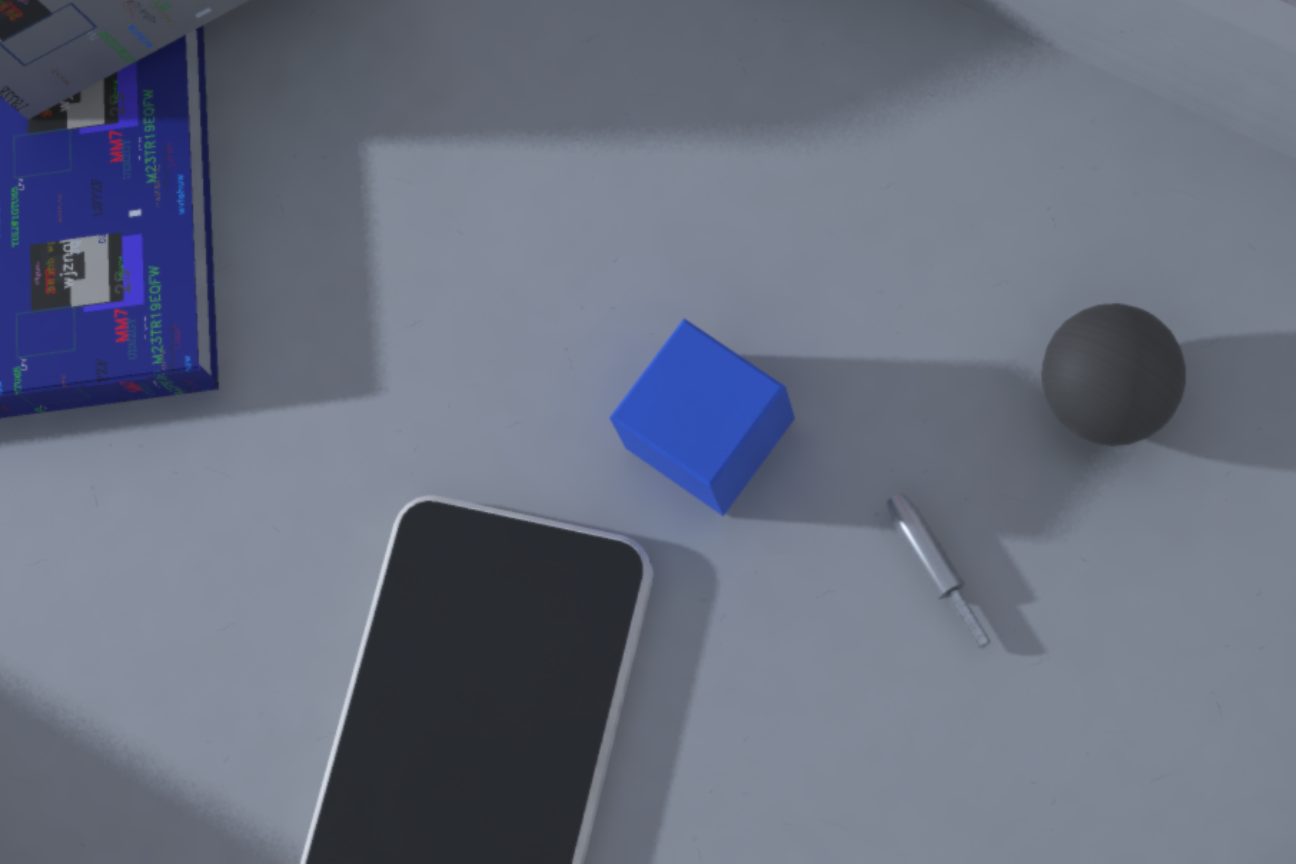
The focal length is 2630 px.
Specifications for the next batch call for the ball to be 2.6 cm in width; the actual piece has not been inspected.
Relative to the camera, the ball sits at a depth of 71.8 cm.
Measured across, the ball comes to 3.9 cm.
